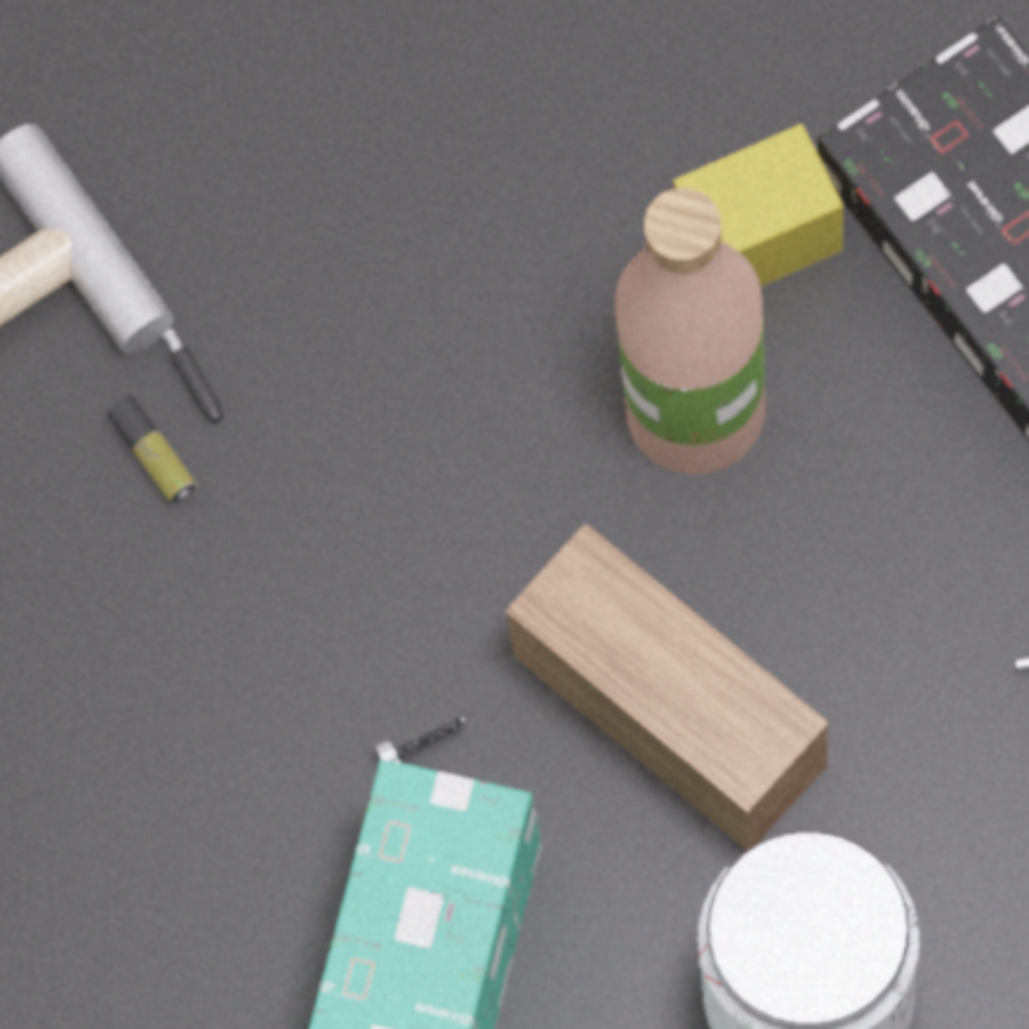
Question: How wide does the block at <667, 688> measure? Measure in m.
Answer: The block at <667, 688>: about 0.06 m.

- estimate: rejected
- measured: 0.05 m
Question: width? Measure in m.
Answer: Using the given value, 0.05 m.

